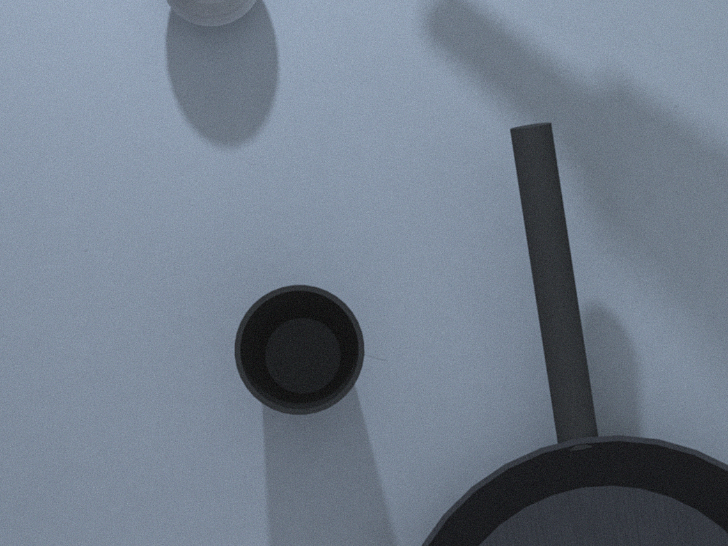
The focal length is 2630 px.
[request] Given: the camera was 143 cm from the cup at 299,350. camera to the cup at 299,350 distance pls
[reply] 143 cm
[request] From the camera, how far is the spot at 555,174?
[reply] Approx. 137 cm
